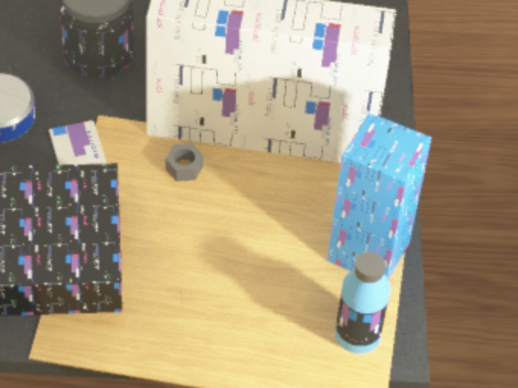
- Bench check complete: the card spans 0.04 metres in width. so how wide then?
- 0.04 metres
